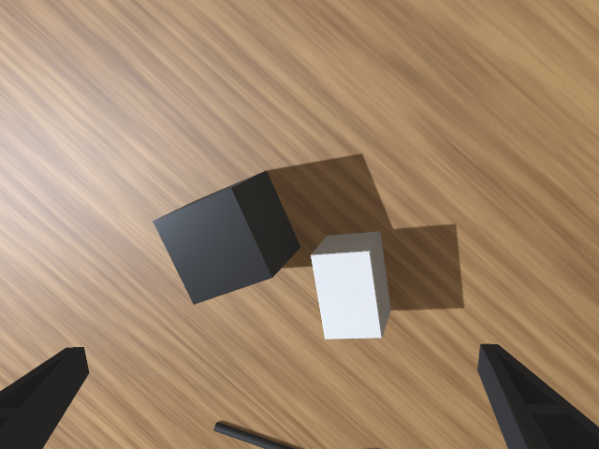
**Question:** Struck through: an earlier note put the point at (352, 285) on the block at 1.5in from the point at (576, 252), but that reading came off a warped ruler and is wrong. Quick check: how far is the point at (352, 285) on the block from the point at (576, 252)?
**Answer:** ~4.1in

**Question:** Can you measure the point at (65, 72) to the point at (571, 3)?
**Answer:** ~9.9in

